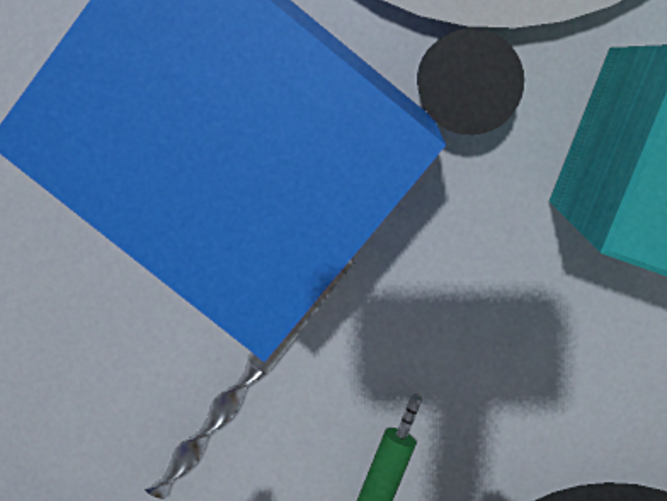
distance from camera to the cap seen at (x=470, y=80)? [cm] 20.2 centimeters
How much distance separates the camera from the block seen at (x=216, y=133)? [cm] 16.5 centimeters
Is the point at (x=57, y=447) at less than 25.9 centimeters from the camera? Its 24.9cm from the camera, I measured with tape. yes
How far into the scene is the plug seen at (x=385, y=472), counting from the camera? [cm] 23.2 centimeters
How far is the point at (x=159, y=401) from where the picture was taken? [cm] 24.3 centimeters
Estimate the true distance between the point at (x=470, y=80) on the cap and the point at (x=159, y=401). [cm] 12.8 centimeters
